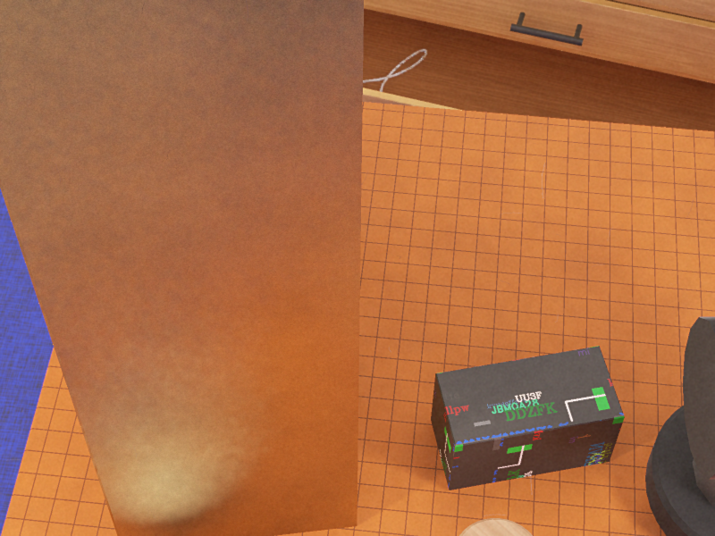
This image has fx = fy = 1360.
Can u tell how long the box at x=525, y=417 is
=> Along its longest axis, the box at x=525, y=417 measures 144 millimeters.
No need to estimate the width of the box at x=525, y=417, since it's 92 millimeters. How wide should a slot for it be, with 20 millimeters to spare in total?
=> That comes to 112 millimeters.
